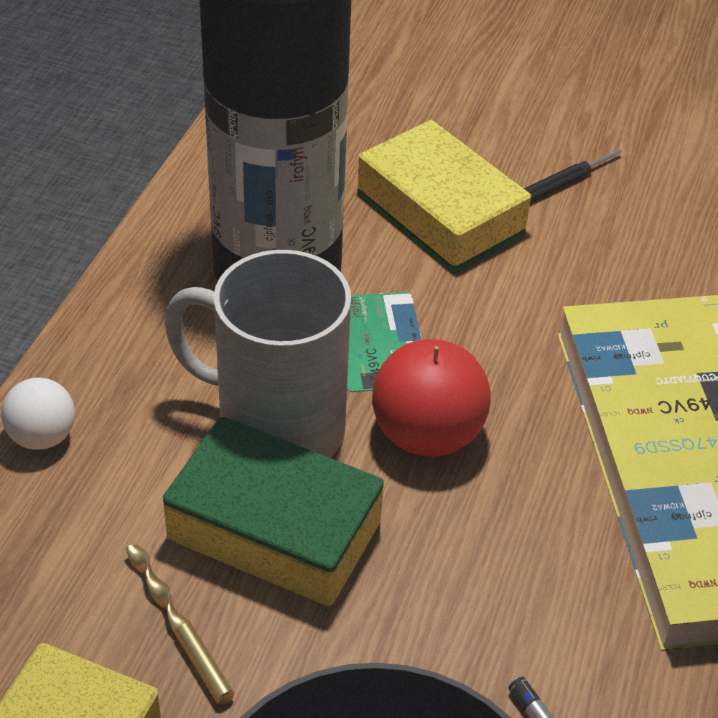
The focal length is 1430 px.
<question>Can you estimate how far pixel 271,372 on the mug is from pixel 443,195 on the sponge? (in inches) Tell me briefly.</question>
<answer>Somewhere around 9.7 in.</answer>
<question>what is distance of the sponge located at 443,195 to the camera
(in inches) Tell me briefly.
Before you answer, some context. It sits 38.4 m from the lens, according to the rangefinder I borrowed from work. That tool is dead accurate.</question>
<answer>Roughly 38.4 in. The 38.4 m figure must have the wrong number or unit.</answer>
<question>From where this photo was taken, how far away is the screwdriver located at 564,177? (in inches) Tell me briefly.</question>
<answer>40.9 in, roughly.</answer>
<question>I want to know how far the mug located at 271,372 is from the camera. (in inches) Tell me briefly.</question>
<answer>About 31 in from the camera.</answer>
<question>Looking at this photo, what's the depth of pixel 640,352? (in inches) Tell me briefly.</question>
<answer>35.3 in, roughly.</answer>
